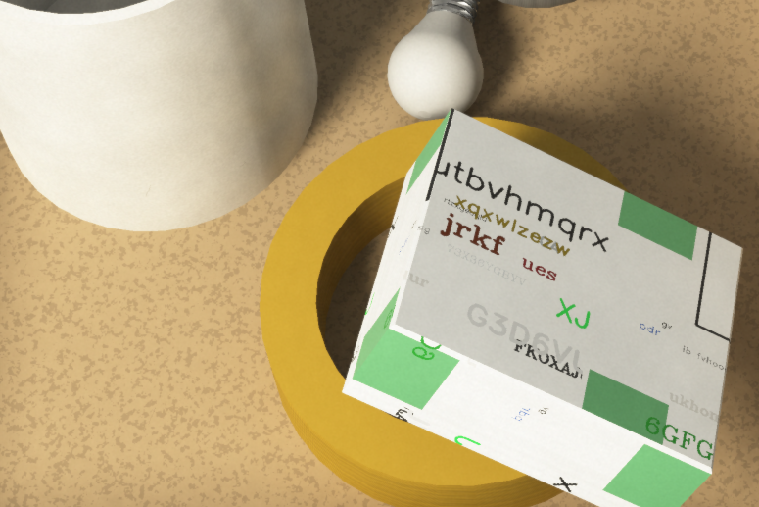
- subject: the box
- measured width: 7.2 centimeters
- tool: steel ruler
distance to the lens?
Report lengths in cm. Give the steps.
True size = 7.2 cm, as given
Endpoints: (386, 245), (721, 394)
Apparent size = √((721 − 386)² + (394 − 245)²) = 367 px
Focal length ≈ 2310 px
Distance = focal length × true size / apparent size = 2310 × 7.2 / 367 = 45.3 cm
